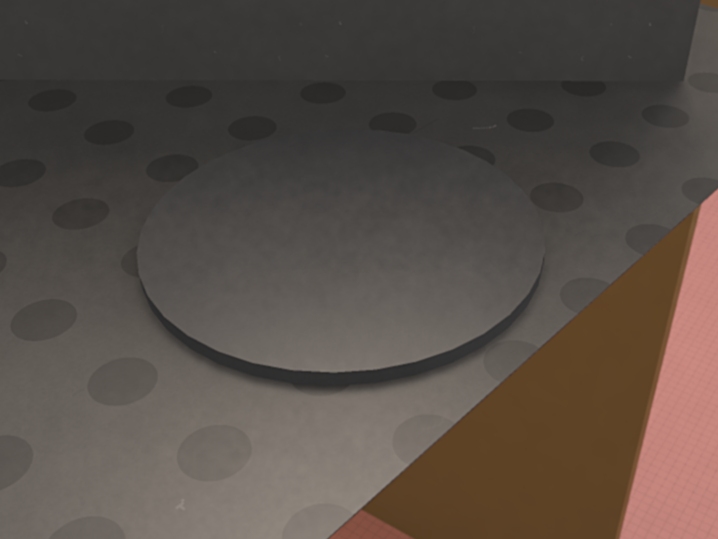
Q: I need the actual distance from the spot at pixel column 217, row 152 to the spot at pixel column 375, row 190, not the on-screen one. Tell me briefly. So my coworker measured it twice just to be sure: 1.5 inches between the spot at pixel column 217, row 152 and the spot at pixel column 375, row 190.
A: Based on your figure, 1.5 inches.
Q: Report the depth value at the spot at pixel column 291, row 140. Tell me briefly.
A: Depth: 7.7 inches.
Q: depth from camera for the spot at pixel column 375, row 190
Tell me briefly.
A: Depth: 7.1 inches.
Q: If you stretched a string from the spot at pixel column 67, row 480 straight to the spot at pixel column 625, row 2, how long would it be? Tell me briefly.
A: Straight line: 6 inches.
